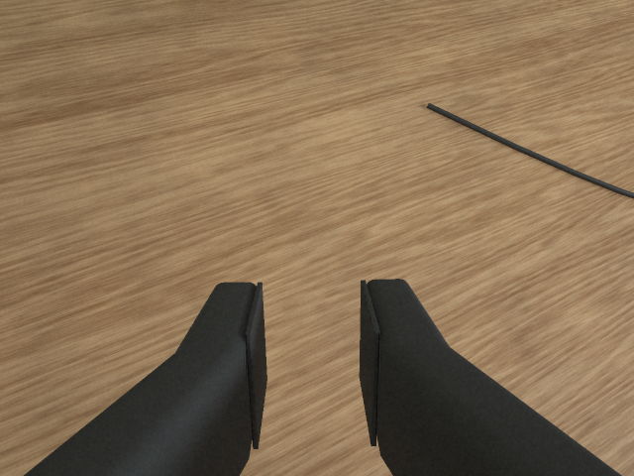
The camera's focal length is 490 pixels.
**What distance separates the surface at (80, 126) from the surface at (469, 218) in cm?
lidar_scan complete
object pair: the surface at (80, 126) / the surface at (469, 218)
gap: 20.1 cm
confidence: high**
20.1

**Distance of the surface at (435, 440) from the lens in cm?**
5.5

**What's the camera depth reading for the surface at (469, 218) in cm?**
25.6

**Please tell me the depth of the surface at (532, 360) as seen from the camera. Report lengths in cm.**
22.3

